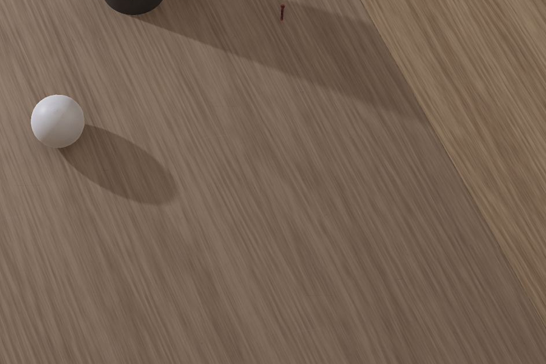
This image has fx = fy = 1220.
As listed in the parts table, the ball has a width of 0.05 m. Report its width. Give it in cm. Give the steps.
Real size = 5.0 cm (your figure)
So the width is 5.0 cm.
